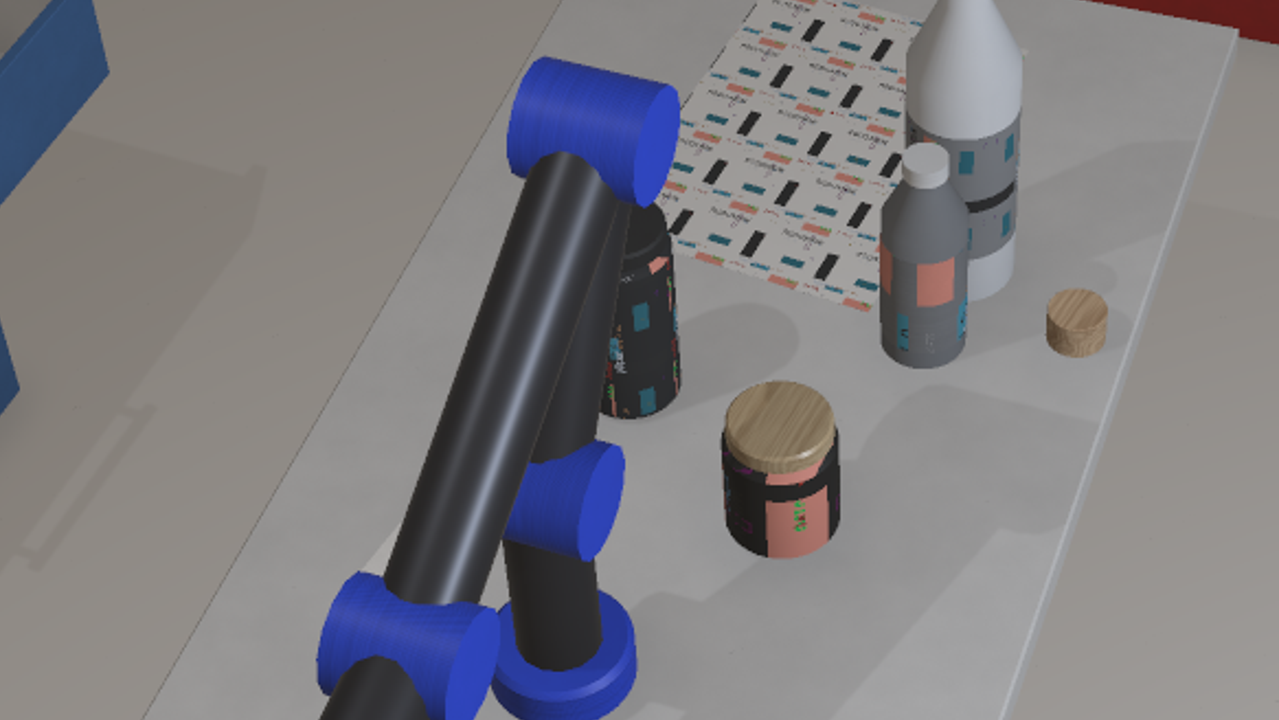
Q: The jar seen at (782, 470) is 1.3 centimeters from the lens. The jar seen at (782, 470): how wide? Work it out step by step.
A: 1.3 centimeters can't be right, so I'll go by the picture.
Distance ≈ 188.4 cm
Edge pixels: (722, 470), (839, 470)
Span in pixels = 839 − 722 = 117 px
Focal length ≈ 3050 px
True span = distance × span in pixels ÷ focal length = 188.4 × 117 ÷ 3050 = 7.2 cm
